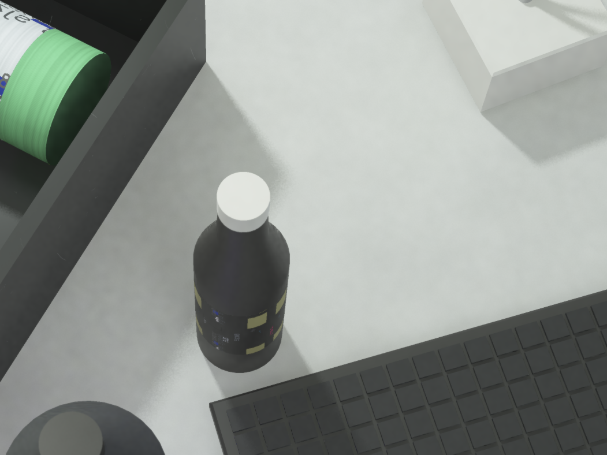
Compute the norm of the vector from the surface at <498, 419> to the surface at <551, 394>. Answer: Approximately 42mm.
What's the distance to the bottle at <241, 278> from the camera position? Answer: Roughly 920mm from the viewpoint.
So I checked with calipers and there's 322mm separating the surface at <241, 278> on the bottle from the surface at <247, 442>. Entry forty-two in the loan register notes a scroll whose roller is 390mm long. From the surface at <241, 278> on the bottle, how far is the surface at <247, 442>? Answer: 322mm
